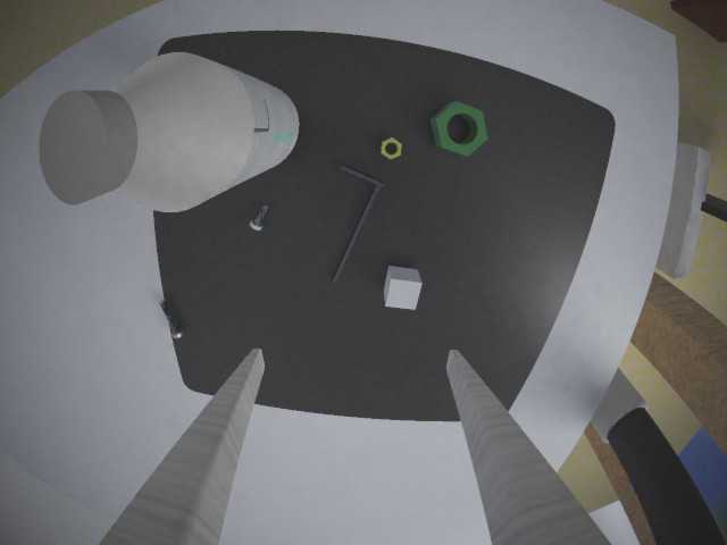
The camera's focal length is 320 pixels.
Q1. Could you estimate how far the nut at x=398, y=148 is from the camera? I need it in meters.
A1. 0.201

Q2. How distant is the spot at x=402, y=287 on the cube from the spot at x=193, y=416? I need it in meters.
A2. 0.302

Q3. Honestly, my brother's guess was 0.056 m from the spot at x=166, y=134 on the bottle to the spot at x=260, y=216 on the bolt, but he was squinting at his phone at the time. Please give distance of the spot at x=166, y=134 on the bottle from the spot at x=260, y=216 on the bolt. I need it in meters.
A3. 0.145

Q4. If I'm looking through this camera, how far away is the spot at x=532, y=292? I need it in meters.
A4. 0.256

